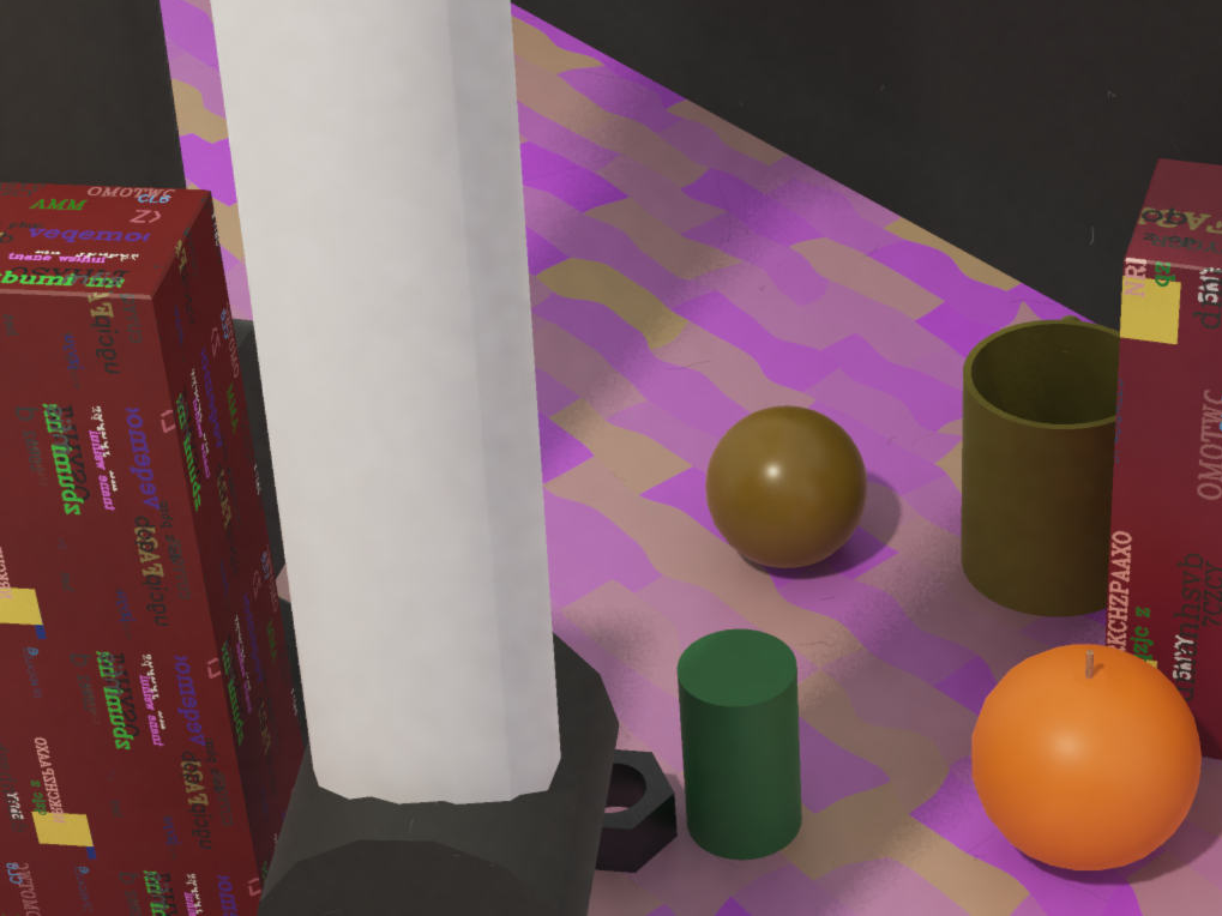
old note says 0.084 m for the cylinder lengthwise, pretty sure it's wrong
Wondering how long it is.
close to 0.078 m
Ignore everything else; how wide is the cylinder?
Roughly 0.039 m.
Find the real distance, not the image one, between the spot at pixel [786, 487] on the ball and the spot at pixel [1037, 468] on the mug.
My estimate is 0.095 m.
